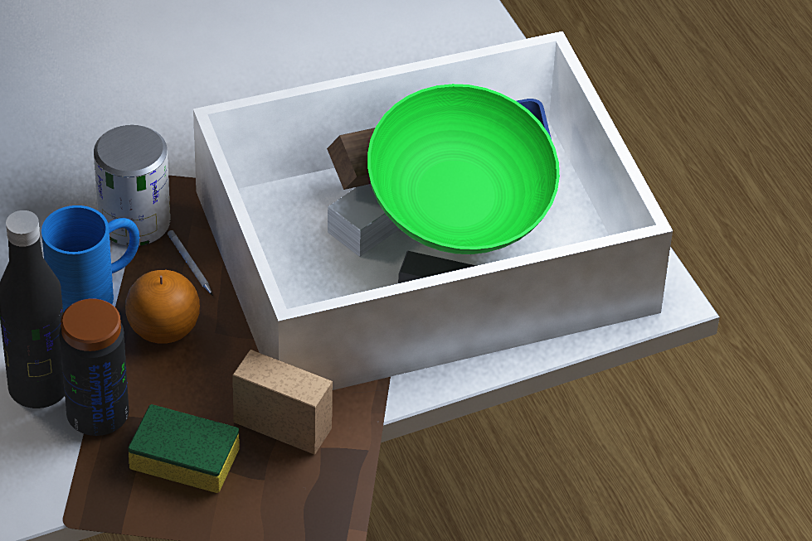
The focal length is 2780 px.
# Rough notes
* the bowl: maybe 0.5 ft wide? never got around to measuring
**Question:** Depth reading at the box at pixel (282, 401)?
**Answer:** 8.6 ft.

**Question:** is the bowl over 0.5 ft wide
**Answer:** Yep

